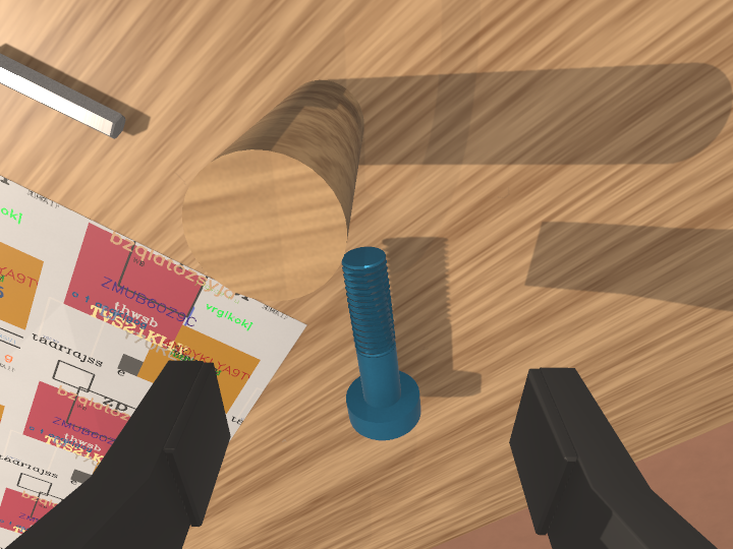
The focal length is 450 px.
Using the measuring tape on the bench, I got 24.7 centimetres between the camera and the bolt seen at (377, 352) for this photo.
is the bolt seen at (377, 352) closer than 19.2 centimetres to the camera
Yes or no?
No.
